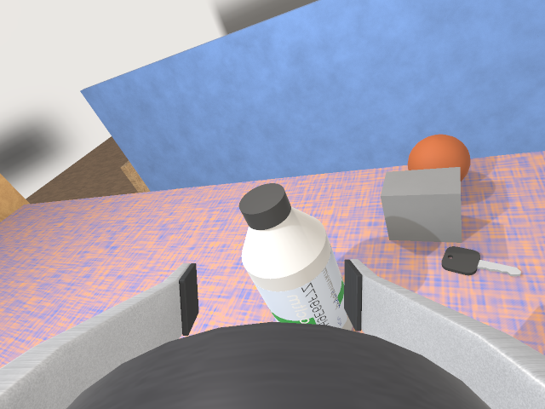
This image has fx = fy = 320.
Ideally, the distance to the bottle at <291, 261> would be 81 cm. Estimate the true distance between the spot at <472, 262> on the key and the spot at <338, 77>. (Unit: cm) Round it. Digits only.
55
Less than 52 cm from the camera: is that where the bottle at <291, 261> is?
Yes
